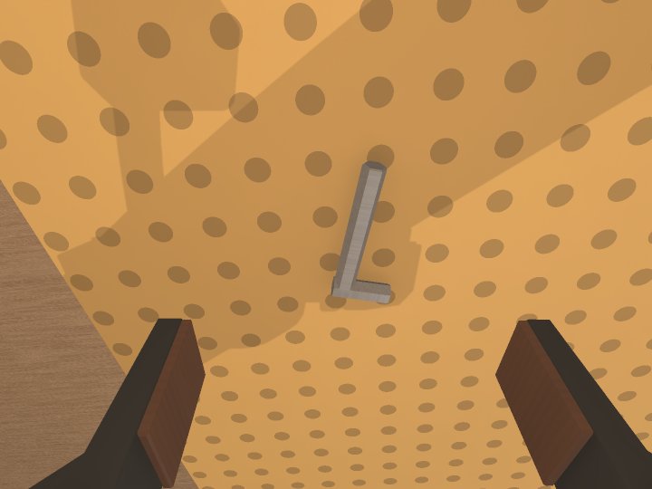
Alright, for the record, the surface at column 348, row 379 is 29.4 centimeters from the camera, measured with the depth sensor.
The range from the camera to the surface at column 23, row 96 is 17.6 centimeters.
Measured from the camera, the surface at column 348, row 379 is 29.4 centimeters away.
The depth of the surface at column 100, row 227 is 21.7 centimeters.
